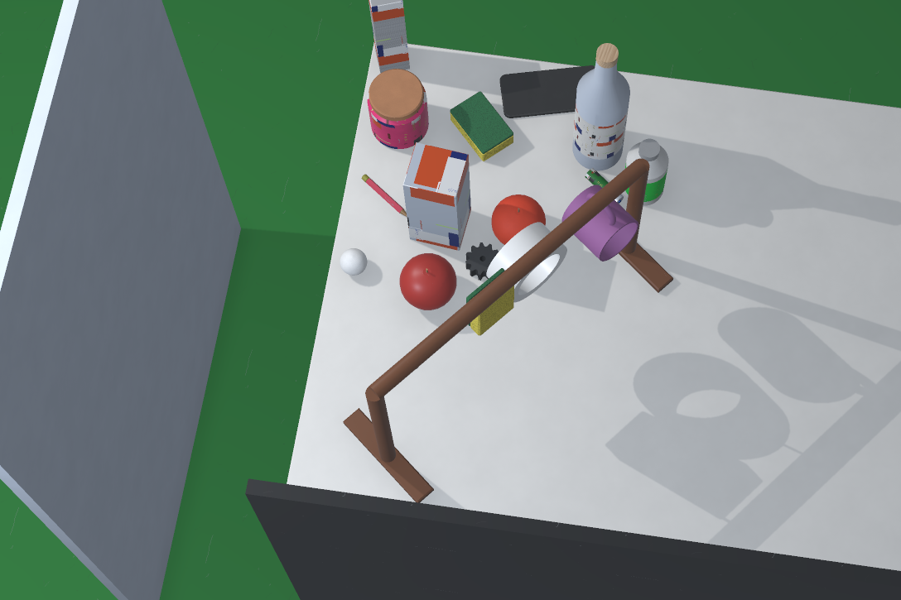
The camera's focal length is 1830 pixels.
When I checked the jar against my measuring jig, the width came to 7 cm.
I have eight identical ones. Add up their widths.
56 cm
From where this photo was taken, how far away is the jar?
221 cm
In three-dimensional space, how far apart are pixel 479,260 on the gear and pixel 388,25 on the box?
31 cm
